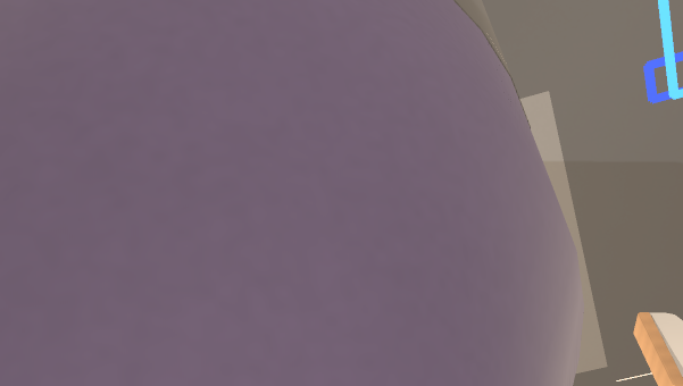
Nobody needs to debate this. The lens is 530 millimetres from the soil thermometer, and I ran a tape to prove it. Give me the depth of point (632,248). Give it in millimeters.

183

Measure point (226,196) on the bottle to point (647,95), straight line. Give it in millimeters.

152

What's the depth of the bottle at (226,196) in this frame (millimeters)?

28

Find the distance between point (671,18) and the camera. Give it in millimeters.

150

